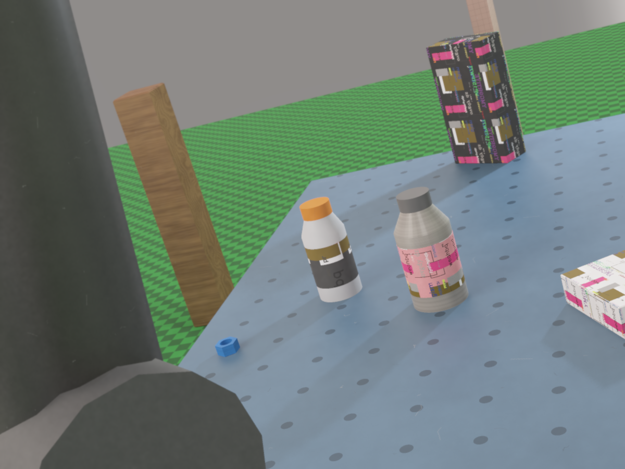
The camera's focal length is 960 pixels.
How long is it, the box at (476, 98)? close to 164mm
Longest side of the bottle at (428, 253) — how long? That's around 112mm.
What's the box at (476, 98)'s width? I'd say 94mm.
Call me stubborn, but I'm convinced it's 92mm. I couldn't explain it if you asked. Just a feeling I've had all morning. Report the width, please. Close to 94mm.
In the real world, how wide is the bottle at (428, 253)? About 50mm across.
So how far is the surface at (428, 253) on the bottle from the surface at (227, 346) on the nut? They're about 211mm apart.
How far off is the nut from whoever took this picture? Maybe 895mm.
